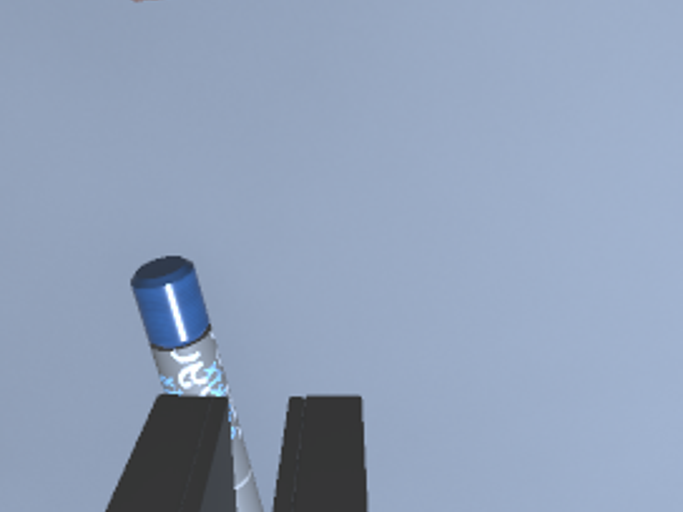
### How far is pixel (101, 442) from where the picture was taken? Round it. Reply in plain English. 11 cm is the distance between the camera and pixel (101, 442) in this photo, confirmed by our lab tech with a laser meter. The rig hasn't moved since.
That's given as 11 cm.

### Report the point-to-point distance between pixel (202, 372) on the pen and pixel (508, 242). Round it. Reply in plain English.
4 cm

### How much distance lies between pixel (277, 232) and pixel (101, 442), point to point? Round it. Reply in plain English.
3 cm

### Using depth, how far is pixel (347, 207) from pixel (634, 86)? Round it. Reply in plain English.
3 cm

